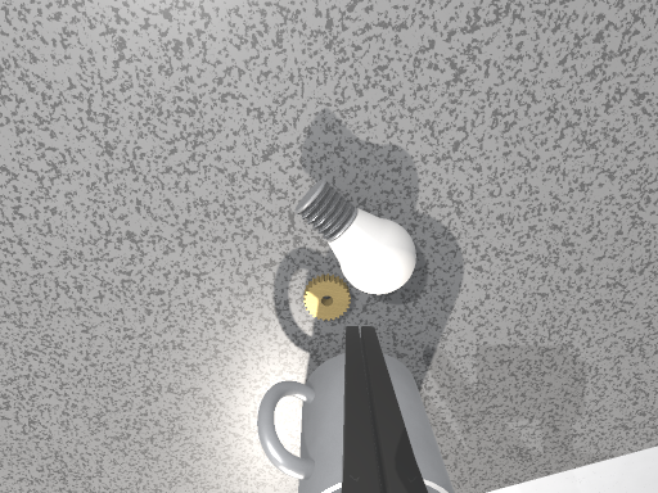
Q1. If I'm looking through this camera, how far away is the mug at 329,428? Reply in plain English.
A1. Estimated at 21.1 cm.

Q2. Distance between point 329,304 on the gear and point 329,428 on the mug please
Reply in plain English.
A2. Close to 7.4 cm.

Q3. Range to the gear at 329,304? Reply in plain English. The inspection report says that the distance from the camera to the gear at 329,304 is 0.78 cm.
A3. It looks closer to 23.8 cm, so I'd double-check that 0.78 cm.

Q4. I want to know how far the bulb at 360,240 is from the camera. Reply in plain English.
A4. 18.9 cm, roughly.

